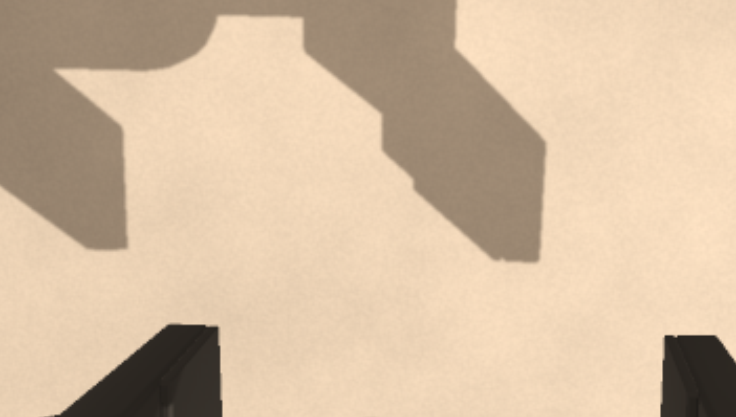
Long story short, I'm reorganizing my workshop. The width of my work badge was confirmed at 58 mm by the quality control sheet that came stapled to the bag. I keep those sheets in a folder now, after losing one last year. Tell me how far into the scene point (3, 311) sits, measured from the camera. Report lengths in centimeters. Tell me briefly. Depth: 17.4 cm.
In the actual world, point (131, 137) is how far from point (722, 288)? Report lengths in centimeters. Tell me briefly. Around 10.3 cm, point to point.
